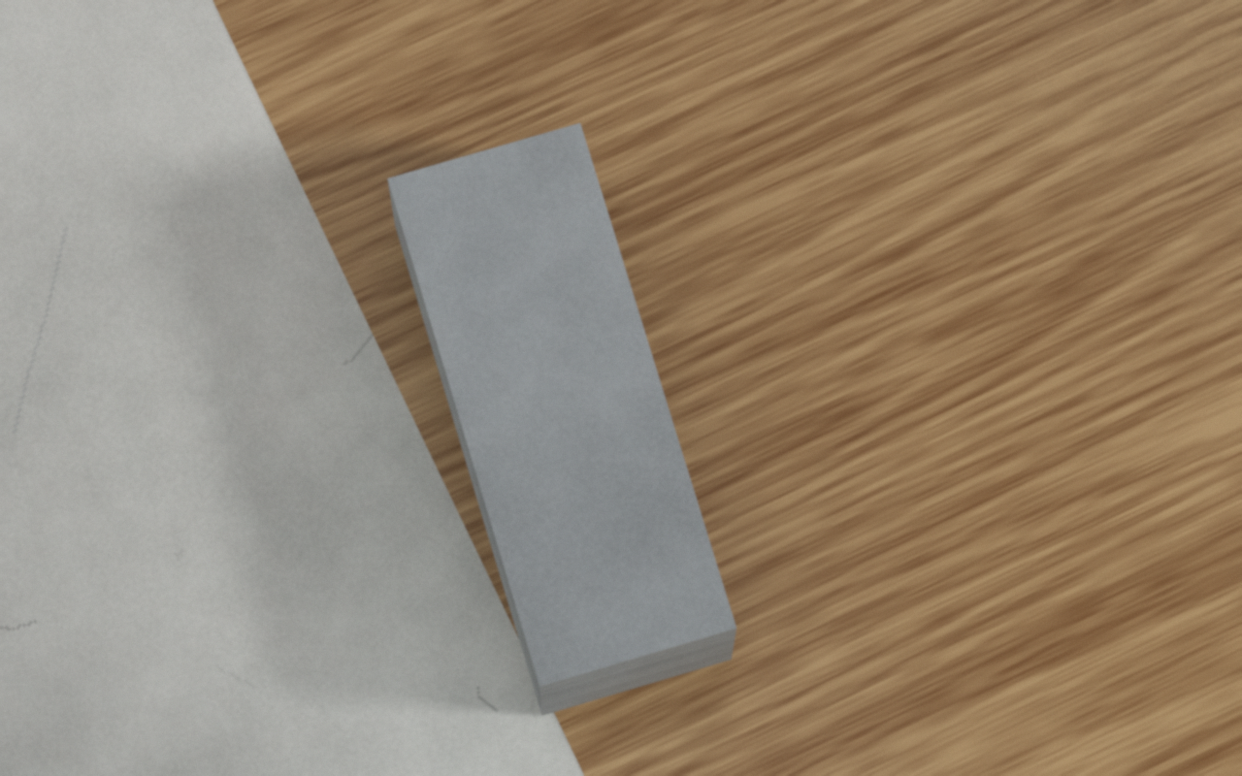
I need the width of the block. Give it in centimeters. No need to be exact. About 4 centimetres.
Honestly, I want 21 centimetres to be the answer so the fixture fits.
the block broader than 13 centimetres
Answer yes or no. No.
